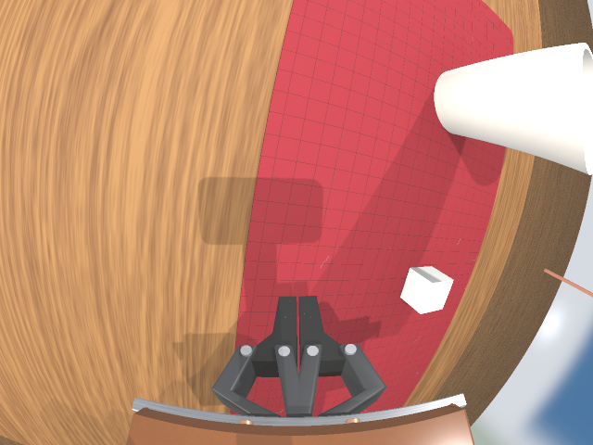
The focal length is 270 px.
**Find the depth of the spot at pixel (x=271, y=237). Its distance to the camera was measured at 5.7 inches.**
It's 5.7 inches, as stated.

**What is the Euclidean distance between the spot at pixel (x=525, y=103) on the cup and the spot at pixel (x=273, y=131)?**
I get 5 inches.

